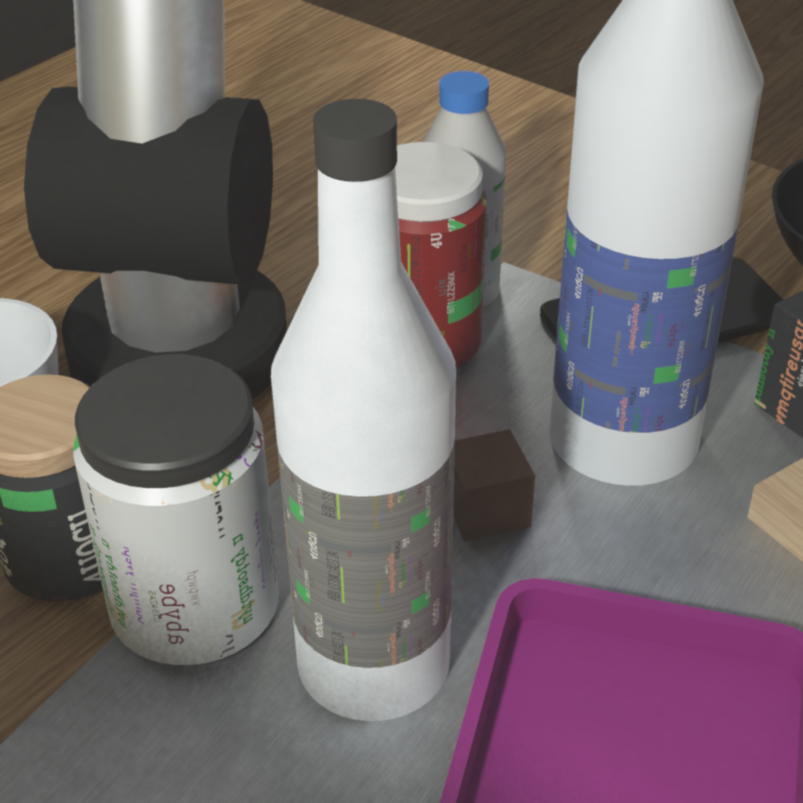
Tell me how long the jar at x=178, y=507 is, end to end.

Around 153 mm.

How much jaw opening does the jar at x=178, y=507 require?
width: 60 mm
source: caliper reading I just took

60 mm.

